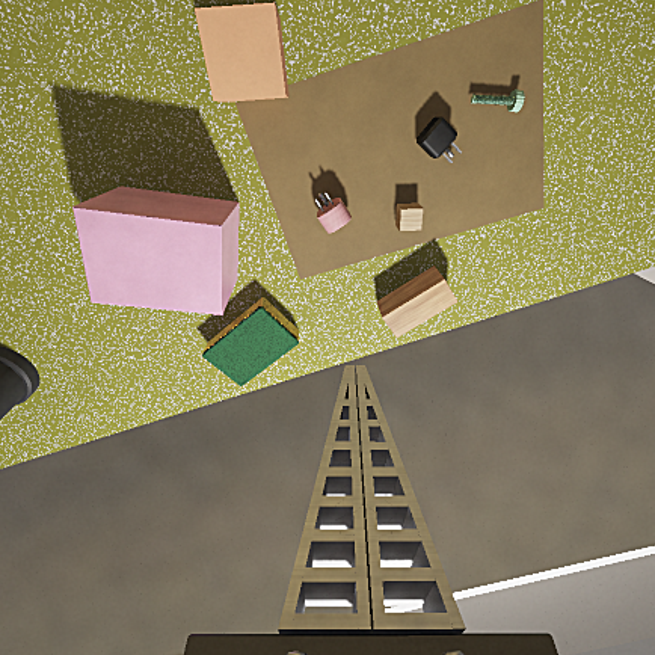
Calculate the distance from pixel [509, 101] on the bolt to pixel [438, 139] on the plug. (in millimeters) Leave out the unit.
81
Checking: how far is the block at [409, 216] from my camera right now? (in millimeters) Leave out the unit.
408
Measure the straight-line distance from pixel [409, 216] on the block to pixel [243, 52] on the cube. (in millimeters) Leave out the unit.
218
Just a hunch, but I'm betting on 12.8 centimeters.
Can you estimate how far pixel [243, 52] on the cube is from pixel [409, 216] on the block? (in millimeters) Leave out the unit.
218
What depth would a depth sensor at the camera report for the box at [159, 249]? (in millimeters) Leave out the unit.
345
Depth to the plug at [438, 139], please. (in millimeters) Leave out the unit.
368
